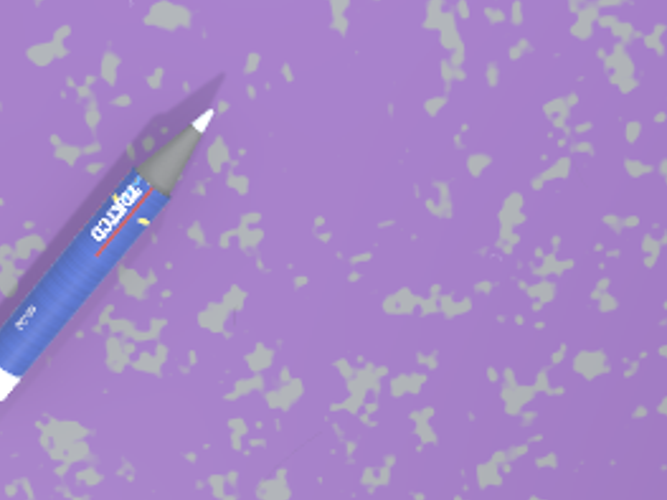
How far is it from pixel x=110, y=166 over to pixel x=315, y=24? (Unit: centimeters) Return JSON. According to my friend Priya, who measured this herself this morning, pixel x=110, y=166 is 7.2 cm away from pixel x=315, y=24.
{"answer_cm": 7.2}
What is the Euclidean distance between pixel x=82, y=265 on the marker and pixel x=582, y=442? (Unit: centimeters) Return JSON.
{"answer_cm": 16.7}
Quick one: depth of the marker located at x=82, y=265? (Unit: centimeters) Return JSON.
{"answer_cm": 29.6}
